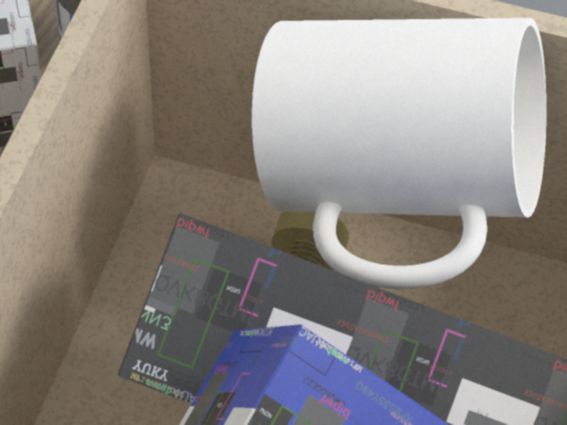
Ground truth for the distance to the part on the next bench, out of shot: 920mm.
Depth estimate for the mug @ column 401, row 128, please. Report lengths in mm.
687
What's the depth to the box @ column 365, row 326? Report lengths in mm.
676
